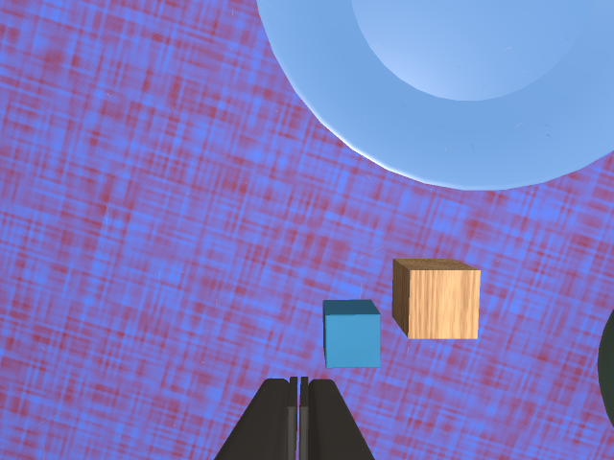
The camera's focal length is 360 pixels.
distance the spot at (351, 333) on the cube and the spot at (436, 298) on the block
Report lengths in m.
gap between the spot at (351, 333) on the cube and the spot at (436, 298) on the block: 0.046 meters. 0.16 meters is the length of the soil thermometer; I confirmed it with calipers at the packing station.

0.046

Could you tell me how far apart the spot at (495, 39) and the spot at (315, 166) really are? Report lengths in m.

0.12

